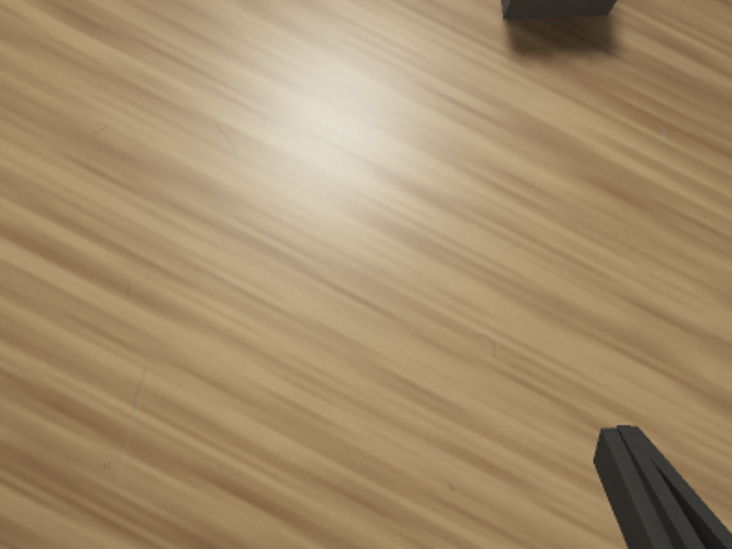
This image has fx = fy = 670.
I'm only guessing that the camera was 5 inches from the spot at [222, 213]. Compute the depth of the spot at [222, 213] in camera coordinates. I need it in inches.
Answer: About 9 inches
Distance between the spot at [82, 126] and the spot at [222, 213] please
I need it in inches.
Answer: About 2 inches
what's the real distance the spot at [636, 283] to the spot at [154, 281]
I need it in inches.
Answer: About 6 inches
